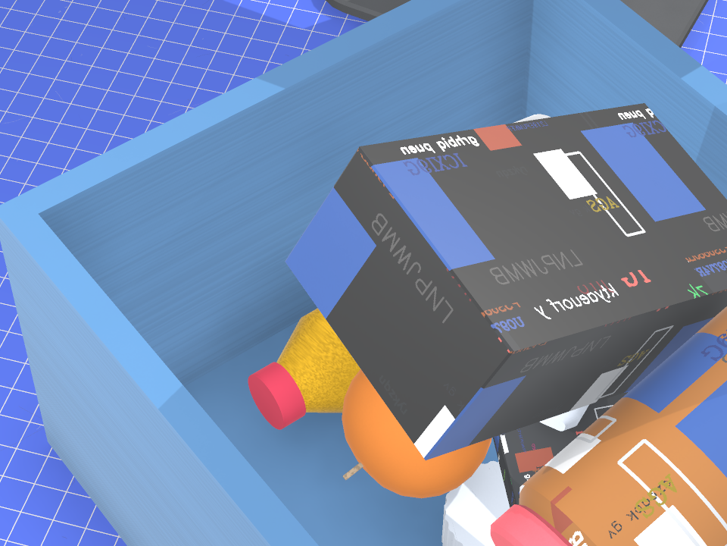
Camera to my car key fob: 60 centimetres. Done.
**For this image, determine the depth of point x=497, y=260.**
Maybe 62 centimetres.

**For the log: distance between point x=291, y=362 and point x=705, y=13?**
Just about 39 centimetres.

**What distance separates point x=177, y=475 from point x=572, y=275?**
They're about 18 centimetres apart.

